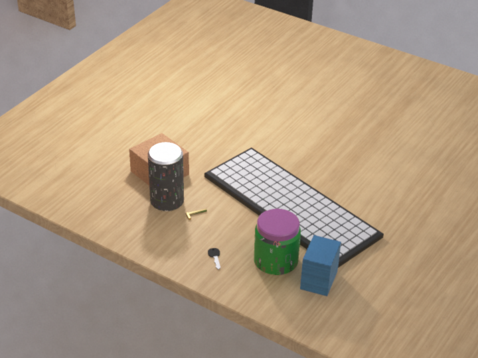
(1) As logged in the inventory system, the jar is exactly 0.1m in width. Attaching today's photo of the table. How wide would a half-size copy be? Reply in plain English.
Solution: That comes to 0.05m.
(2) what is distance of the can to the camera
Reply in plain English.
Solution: The range from the camera to the can is 2.26m.
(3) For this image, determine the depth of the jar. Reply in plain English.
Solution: The jar is at a depth of 2.1m.
